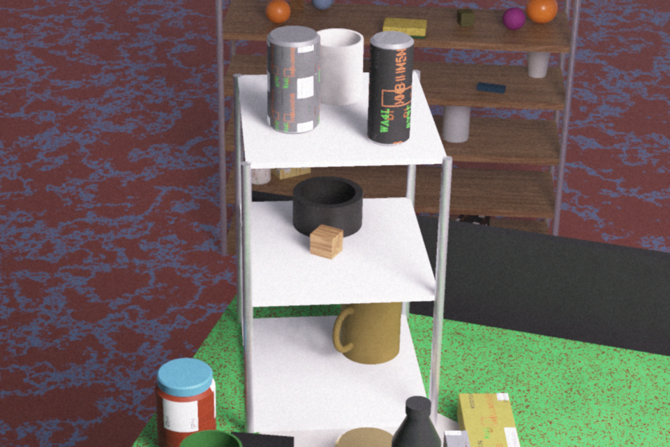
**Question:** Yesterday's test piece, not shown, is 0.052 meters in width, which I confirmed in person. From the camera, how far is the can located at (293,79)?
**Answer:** Roughly 1.85 meters.

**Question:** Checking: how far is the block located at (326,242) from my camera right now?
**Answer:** Roughly 2 meters.

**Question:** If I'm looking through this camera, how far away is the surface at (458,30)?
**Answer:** Roughly 3.74 meters.

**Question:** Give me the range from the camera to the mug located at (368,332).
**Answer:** Roughly 2.11 meters.

